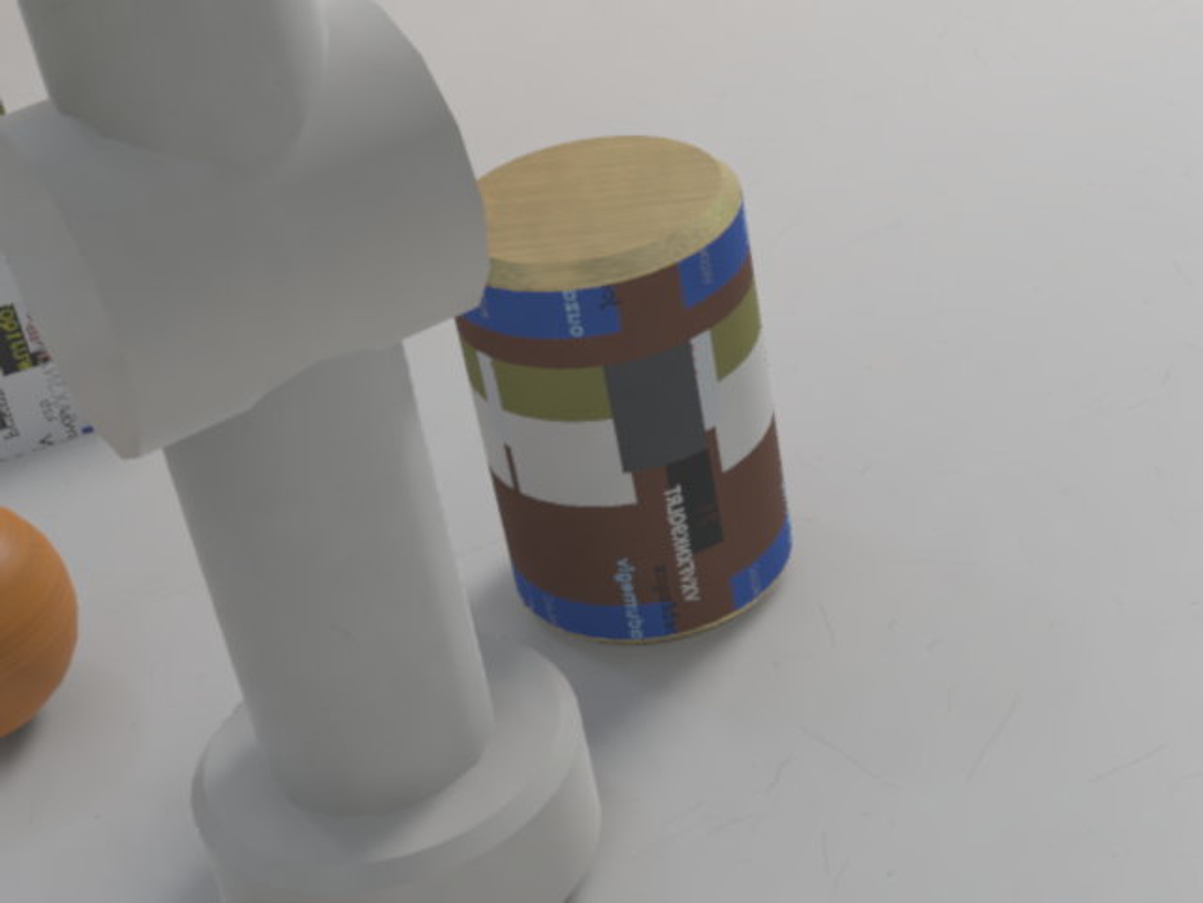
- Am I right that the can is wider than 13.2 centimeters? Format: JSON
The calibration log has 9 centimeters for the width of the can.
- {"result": false}
